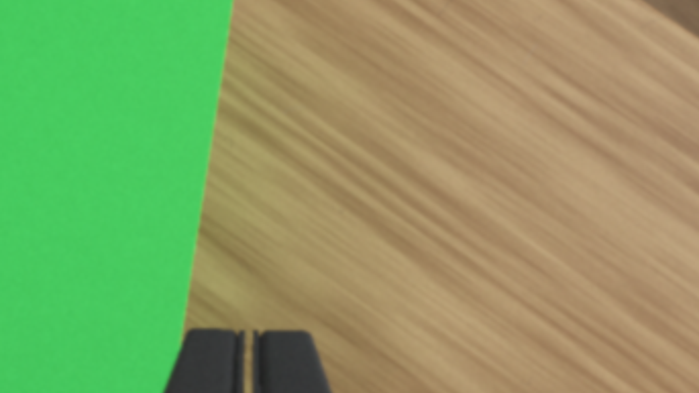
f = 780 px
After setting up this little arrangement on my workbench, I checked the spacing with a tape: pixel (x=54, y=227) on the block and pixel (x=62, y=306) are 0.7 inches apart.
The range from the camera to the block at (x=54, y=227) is 6.6 inches.
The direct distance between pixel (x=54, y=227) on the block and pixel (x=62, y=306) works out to 0.7 inches.
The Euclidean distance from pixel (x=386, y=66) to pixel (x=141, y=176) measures 4.3 inches.
